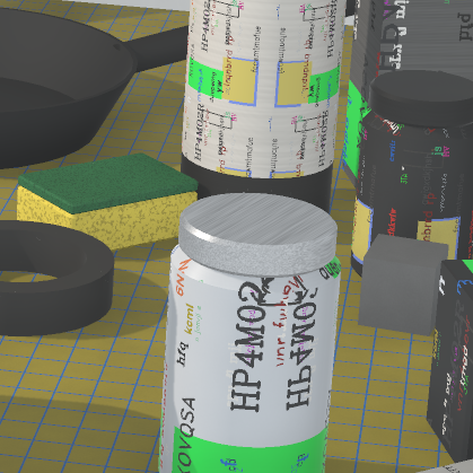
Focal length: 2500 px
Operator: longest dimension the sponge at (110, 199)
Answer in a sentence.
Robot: Along its longest axis, the sponge at (110, 199) measures 9.9cm.
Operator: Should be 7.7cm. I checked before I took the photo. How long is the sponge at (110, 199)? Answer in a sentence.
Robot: Along its longest axis, the sponge at (110, 199) measures 7.7cm.
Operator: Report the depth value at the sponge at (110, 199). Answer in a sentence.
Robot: The z-distance from the camera to the sponge at (110, 199) is 107.4cm.
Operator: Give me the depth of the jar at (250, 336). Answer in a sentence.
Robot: Along the camera's viewing axis, the jar at (250, 336) is 82.6cm out.
